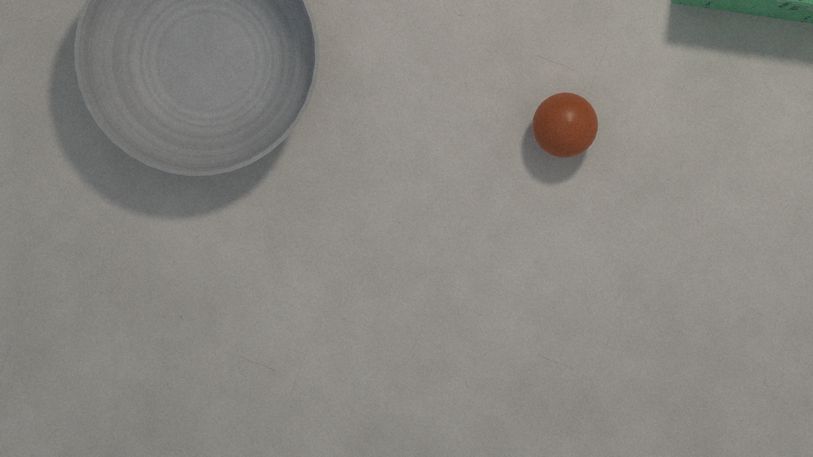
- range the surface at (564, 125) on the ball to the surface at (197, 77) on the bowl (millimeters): 270
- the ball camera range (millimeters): 801
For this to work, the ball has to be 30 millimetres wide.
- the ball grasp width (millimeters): 46
